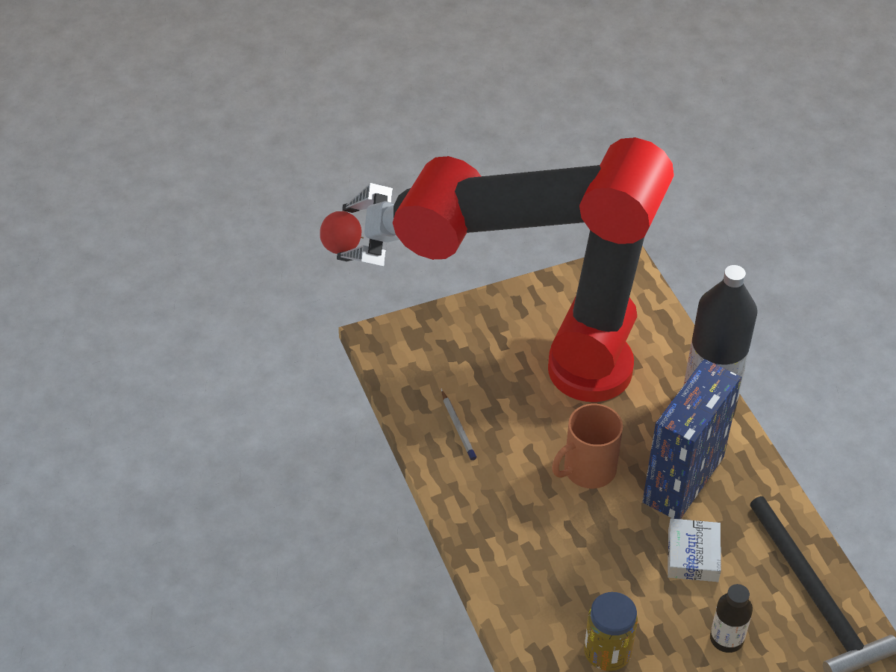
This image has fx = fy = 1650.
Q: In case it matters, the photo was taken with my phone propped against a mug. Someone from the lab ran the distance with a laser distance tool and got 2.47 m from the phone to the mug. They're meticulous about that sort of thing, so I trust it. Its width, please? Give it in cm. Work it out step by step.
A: Distance from the camera = 247.0 cm (from the question)
Opposite edges: (567, 436), (618, 455)
Apparent span = sqrt((618 - 567)^2 + (455 - 436)^2) = 54 px
Real span = distance from the camera * apparent span / focal length = 247.0 * 54 / 1650 = 8.1 cm
